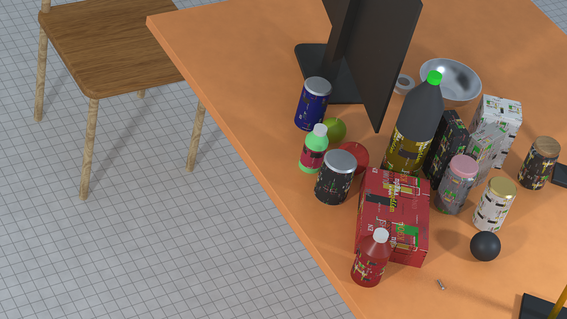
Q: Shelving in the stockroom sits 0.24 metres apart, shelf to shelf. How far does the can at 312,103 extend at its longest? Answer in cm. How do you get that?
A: Distance ≈ 268.8 cm
Edge pixels: (305, 131), (320, 77)
Size in pixels = √((320 − 305)² + (131 − 77)²) = 56 px
Focal length ≈ 1170 px
Physical size = distance × size in pixels ÷ focal length = 268.8 × 56 ÷ 1170 = 12.9 cm
